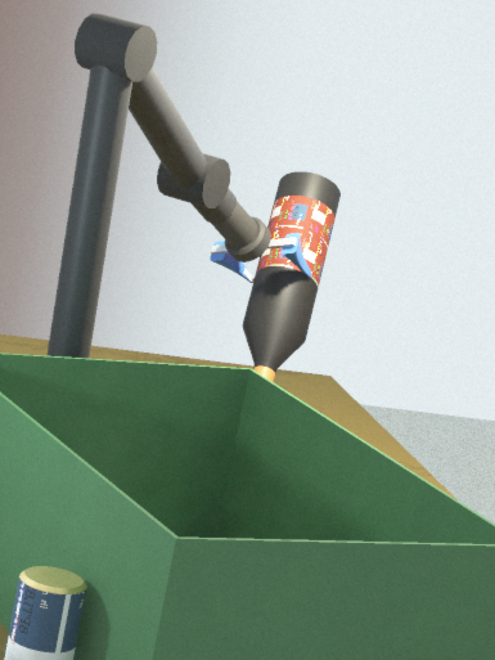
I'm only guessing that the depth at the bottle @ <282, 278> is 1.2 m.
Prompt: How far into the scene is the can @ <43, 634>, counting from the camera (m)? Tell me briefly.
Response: 2.31 m, roughly.

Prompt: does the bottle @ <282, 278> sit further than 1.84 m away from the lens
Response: Yes.

